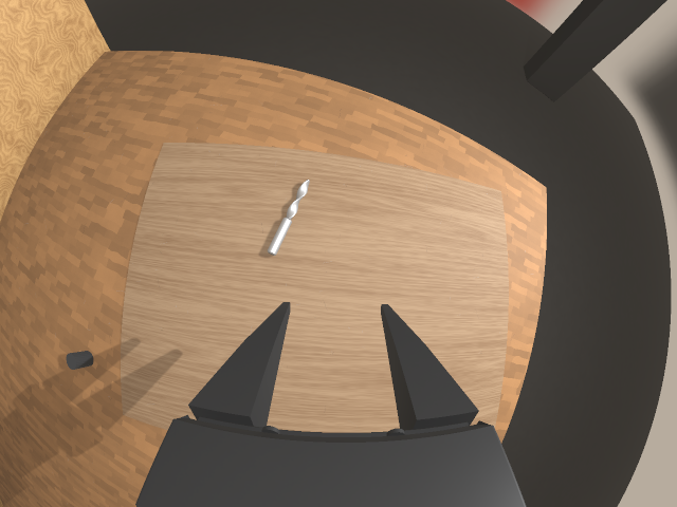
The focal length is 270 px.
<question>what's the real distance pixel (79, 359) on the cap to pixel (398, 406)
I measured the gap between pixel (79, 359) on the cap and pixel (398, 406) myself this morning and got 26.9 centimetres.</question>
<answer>26.9 centimetres</answer>
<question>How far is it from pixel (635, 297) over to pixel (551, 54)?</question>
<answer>roughly 179.6 centimetres</answer>
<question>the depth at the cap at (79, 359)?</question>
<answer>roughly 15.1 centimetres</answer>
